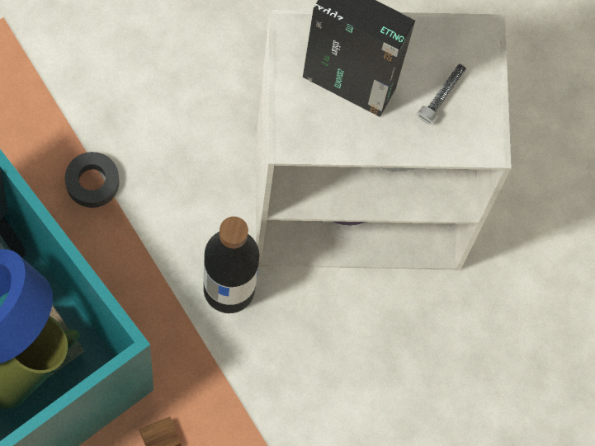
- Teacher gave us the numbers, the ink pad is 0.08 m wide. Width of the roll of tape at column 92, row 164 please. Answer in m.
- 0.06 m
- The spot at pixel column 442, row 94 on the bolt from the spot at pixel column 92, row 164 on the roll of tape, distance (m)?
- 0.51 m
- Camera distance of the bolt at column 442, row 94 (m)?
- 1.88 m
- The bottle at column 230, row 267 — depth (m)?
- 2.04 m
